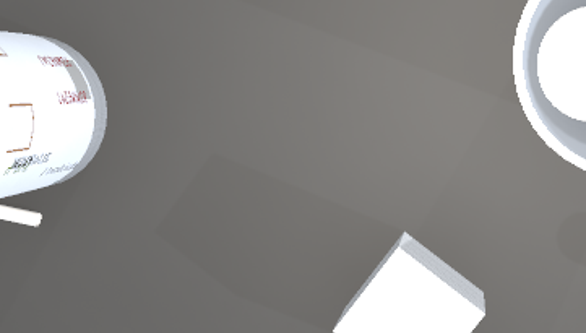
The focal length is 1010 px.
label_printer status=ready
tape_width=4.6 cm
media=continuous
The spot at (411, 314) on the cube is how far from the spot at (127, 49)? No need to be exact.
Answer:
around 17 cm
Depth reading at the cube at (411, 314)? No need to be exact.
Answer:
around 39 cm
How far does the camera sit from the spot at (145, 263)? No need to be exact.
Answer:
around 45 cm
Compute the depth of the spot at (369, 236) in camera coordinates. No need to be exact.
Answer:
around 44 cm
